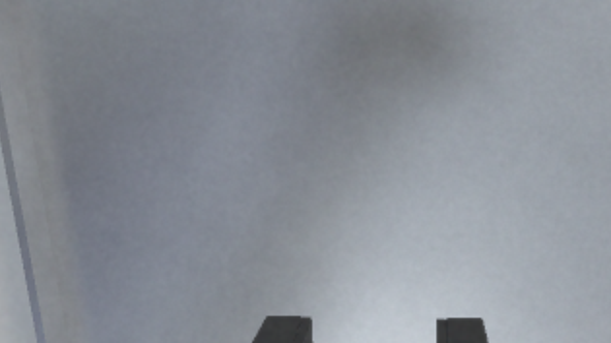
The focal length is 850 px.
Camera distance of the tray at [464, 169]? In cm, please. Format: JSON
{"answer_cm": 26.2}
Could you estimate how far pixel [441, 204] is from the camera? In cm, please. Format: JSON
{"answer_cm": 26.6}
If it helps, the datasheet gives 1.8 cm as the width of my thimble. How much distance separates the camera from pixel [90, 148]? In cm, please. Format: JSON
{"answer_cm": 27.5}
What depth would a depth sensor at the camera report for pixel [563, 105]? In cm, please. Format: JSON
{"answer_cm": 25.3}
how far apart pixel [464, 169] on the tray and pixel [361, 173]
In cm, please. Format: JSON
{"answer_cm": 3.2}
